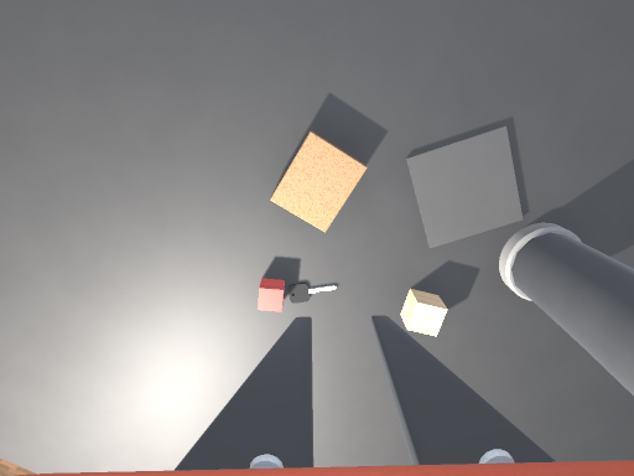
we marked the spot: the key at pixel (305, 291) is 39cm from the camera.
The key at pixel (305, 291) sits 39cm from the camera.
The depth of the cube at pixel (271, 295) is 37cm.
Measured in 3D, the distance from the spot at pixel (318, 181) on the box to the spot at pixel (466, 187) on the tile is 13cm.
